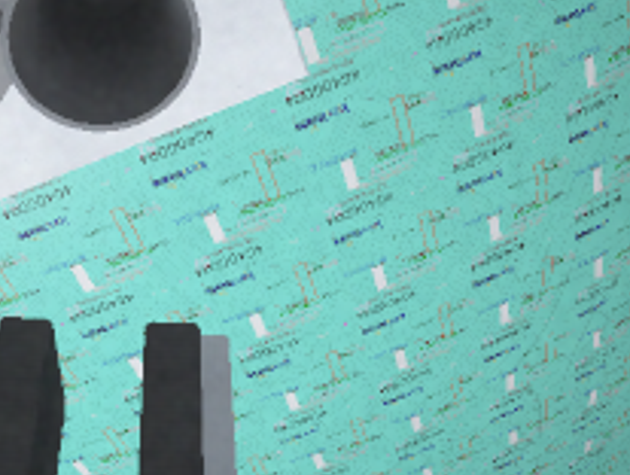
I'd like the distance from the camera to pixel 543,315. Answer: Approx. 1.603 meters.
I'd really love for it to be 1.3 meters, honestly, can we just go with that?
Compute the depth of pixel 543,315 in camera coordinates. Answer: Approx. 1.603 meters.
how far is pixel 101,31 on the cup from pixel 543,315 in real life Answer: Approx. 1.461 meters.
